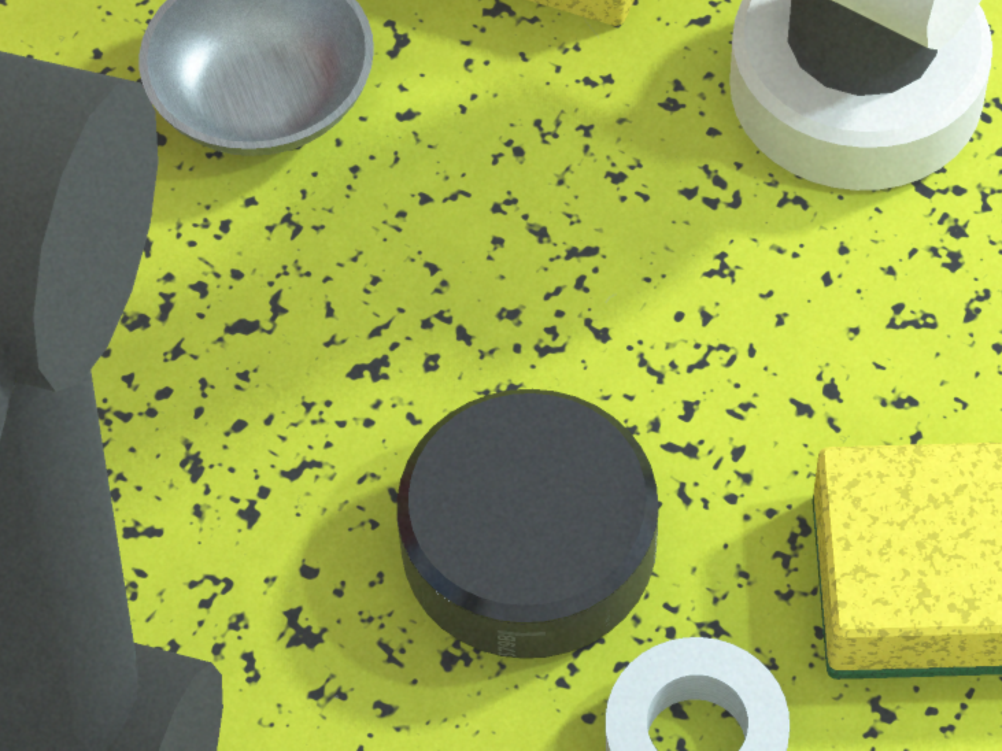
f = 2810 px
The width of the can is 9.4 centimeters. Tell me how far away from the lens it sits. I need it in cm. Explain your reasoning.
Real size = 9.4 cm (as stated)
Edge pixels: (399, 531), (656, 515)
Apparent size = sqrt((656 - 399)^2 + (531 - 515)^2) = 257 px
Depth = focal length * real size / apparent size = 2810 * 9.4 / 257 = 102.8 cm
